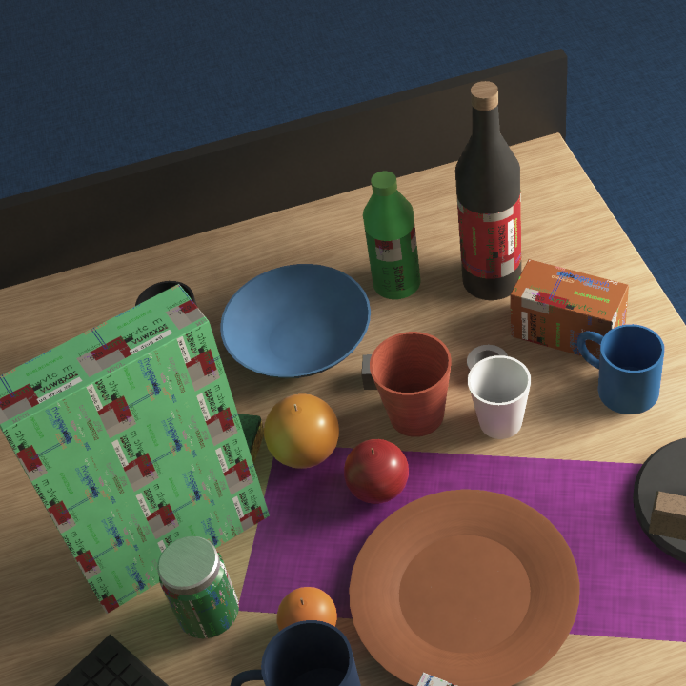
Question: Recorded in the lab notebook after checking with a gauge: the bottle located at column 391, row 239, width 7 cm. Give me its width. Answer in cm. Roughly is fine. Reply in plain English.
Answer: 7 cm, as you mentioned.

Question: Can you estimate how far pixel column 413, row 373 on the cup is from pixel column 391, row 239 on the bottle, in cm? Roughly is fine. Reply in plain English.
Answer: I get 20 cm.

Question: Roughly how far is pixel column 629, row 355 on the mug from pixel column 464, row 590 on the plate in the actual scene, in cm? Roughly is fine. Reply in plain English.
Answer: 42 cm

